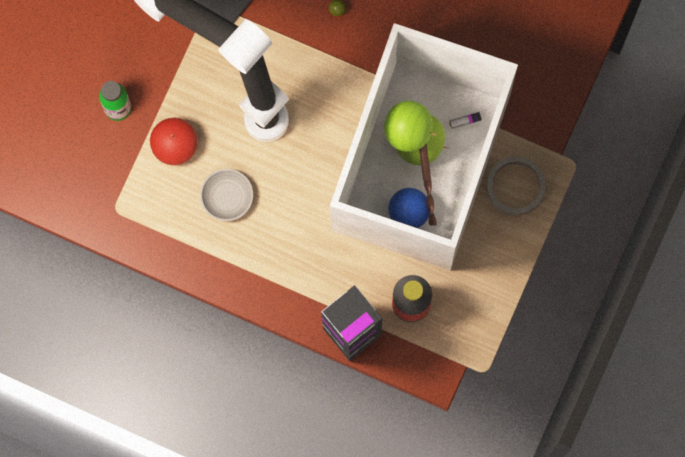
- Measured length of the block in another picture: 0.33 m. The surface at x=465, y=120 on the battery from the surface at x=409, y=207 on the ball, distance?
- 0.18 m
